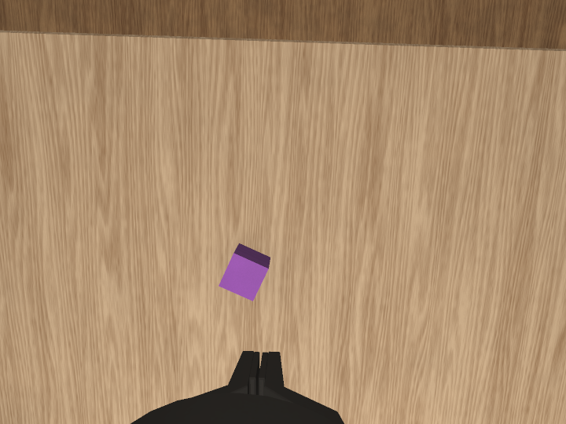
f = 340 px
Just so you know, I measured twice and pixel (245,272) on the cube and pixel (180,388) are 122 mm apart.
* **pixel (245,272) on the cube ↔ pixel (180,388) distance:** 122 mm
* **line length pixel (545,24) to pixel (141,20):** 990 mm
